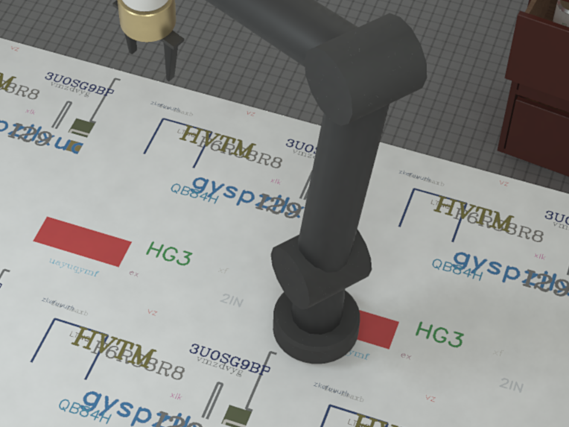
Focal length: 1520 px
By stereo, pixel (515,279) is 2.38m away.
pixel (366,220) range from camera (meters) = 2.45
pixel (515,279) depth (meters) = 2.38
